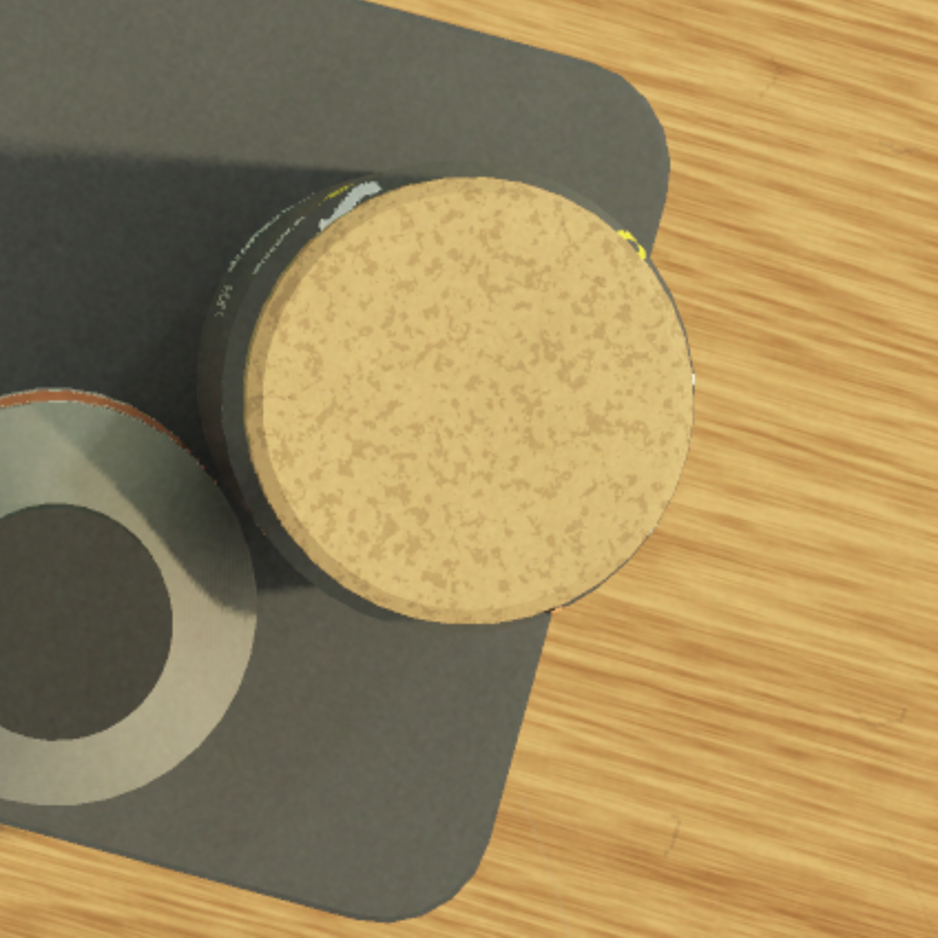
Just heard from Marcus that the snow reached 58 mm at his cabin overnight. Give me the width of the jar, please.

62 mm

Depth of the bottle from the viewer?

667 mm

